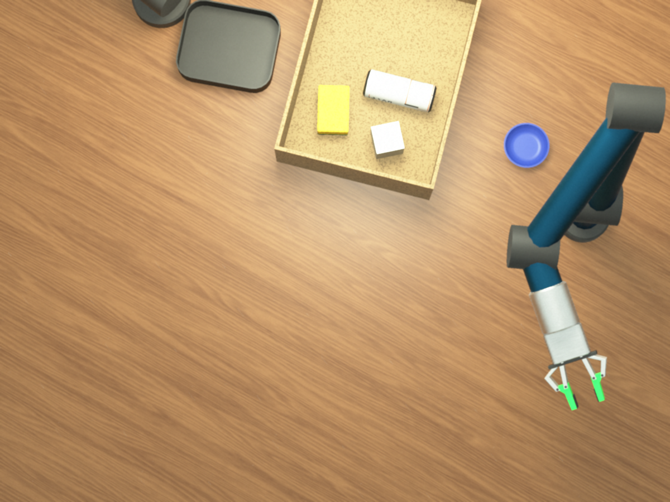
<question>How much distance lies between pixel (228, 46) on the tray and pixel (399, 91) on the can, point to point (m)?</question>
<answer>0.35</answer>
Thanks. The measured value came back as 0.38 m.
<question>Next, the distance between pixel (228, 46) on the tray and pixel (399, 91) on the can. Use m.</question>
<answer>0.38</answer>
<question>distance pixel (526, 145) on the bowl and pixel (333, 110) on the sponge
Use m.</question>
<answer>0.41</answer>
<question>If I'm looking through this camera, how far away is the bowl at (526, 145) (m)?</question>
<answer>3.19</answer>
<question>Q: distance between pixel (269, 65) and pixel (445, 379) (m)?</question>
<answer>0.76</answer>
